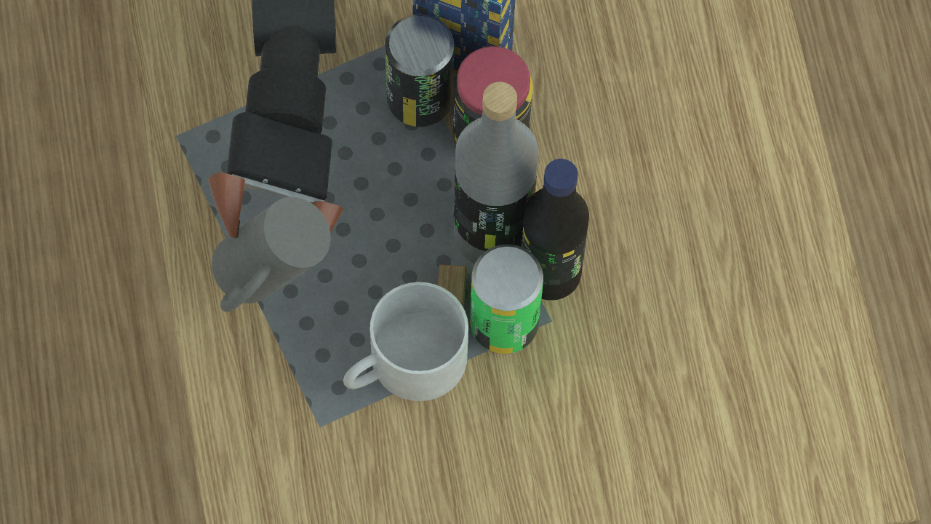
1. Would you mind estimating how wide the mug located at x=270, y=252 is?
0.07 m wide.
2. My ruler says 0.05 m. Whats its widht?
No need to estimate: it's 0.05 m.
